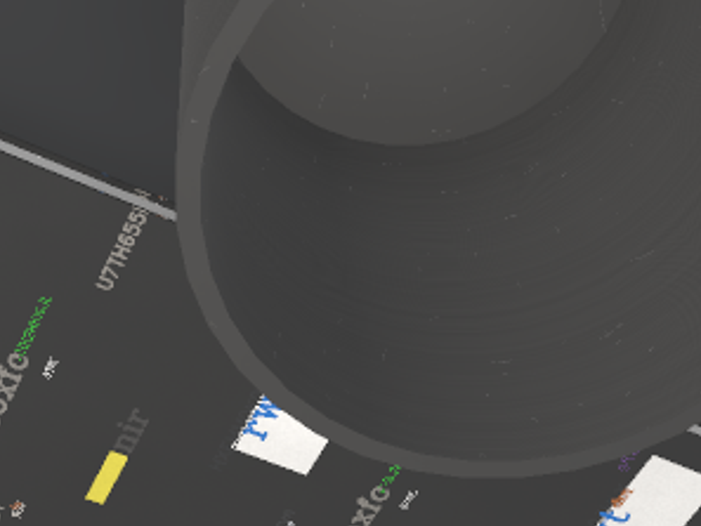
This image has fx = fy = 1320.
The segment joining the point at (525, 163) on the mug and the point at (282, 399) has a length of 0.097 m.
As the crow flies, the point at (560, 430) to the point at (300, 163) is 0.081 m.
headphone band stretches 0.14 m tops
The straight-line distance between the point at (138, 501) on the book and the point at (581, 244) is 0.133 m.
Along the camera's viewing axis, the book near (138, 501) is 0.305 m out.
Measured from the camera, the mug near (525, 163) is 0.253 m away.
